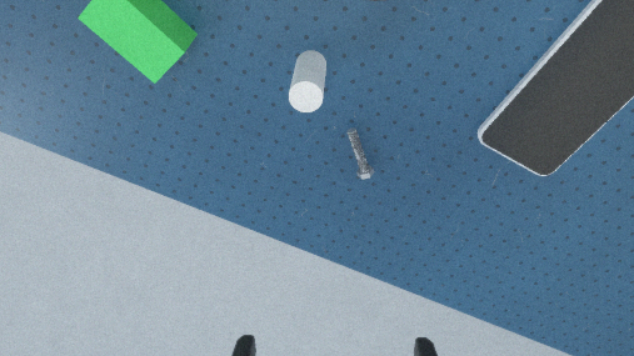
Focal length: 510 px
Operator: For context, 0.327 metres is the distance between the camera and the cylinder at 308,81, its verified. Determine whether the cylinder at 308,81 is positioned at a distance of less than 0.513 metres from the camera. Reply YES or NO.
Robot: YES
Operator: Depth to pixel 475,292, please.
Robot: ~0.506 metres
